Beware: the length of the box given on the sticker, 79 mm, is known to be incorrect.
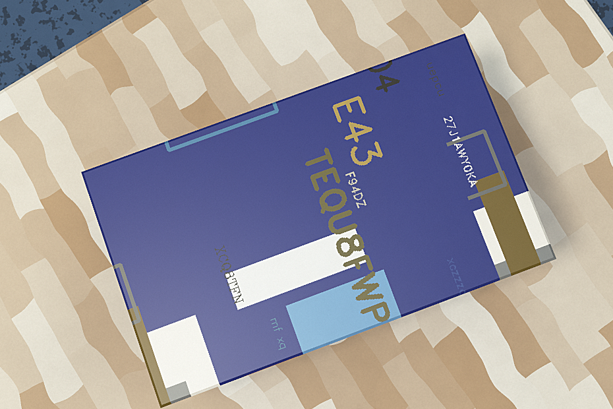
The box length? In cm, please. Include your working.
Depth ≈ 26.7 cm
Edge pixels: (121, 289), (510, 144)
Apparent size = √((510 - 121)² + (289 - 144)²) = 415 px
Focal length ≈ 880 px
Real size = depth · apparent size / focal length = 26.7 · 415 / 880 = 12.6 cm
